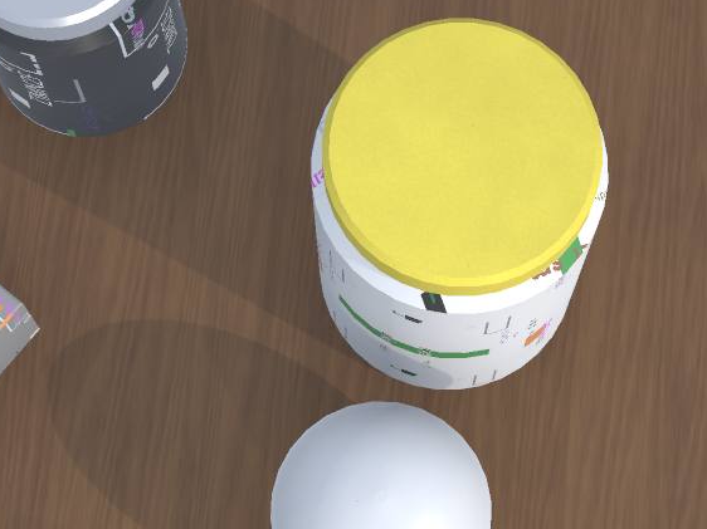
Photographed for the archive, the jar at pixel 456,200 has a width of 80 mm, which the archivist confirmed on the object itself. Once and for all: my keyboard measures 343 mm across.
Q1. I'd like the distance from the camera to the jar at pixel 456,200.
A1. 599 mm

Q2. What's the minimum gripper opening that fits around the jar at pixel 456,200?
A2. 80 mm

